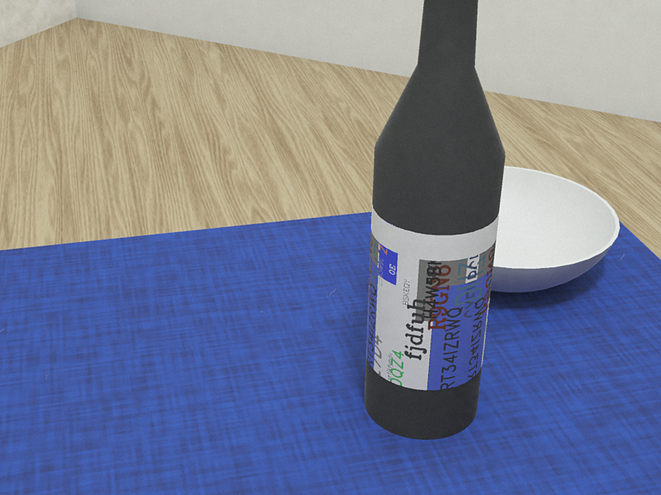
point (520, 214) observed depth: 88cm.
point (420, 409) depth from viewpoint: 63cm.
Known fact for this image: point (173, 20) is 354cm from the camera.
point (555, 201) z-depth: 87cm.
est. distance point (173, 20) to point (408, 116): 314cm.
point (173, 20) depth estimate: 354cm.
